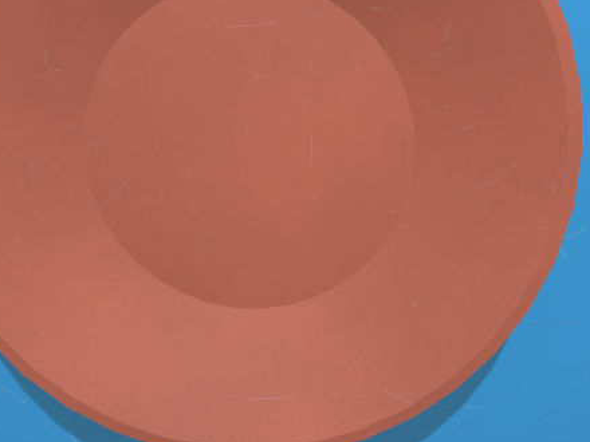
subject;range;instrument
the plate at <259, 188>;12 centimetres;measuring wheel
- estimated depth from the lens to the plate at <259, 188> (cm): 12
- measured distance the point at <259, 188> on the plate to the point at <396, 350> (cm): 4
